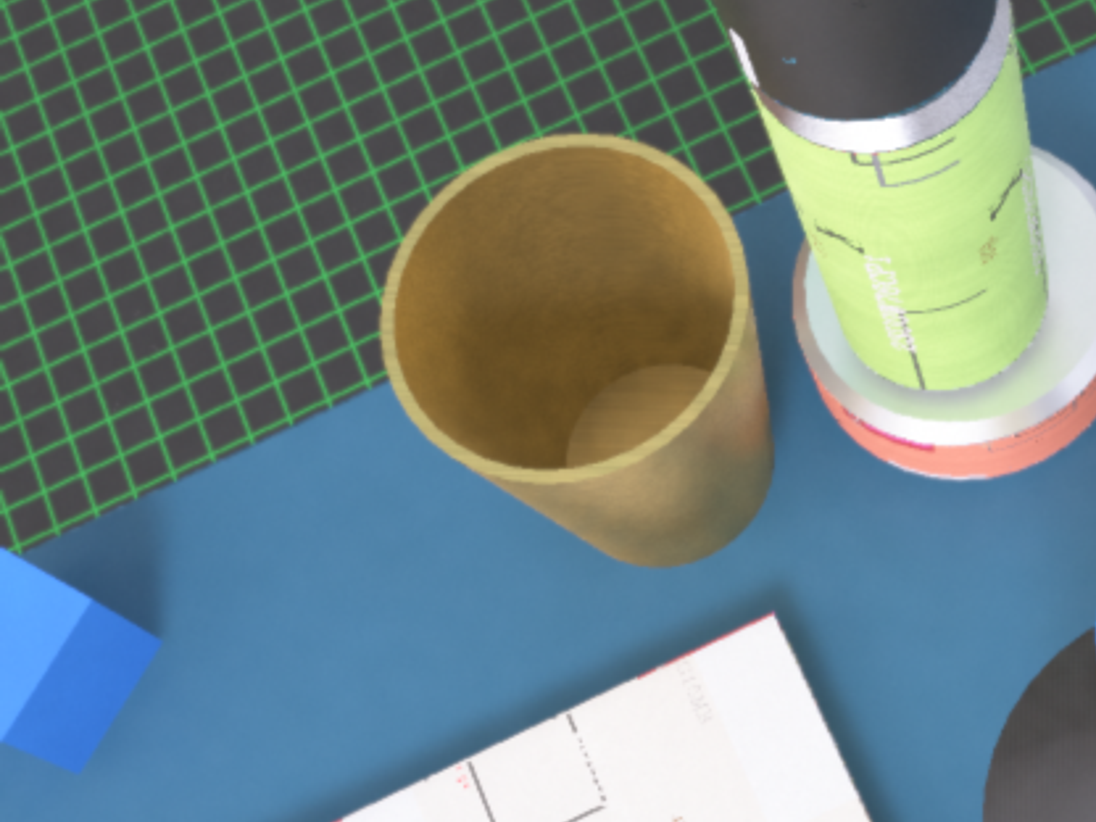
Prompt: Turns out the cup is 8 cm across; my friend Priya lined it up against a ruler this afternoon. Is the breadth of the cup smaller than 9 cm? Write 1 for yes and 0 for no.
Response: 1

